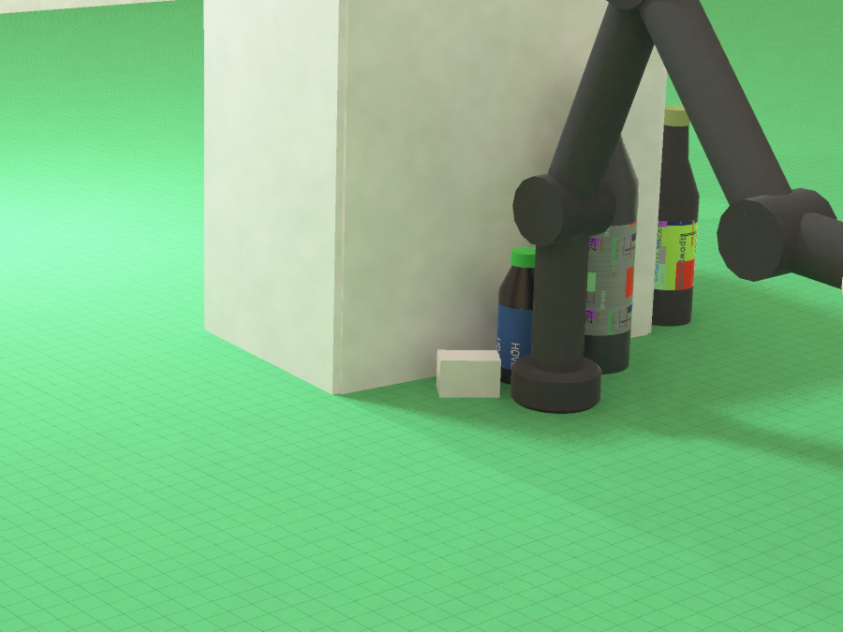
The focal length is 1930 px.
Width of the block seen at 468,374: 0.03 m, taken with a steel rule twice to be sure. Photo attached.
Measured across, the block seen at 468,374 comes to 0.03 m.
